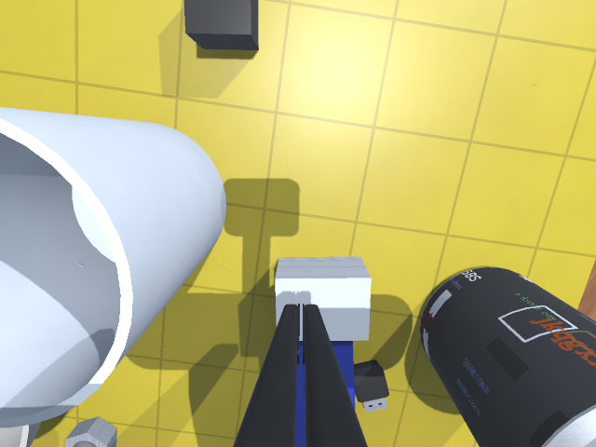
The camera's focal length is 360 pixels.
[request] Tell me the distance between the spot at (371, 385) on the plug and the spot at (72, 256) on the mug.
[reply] About 0.184 m
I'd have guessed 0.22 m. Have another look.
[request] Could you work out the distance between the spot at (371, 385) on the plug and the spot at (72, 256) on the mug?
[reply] About 0.184 m
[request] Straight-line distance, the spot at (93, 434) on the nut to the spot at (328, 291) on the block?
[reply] About 0.18 m
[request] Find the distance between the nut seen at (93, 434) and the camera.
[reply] About 0.222 m
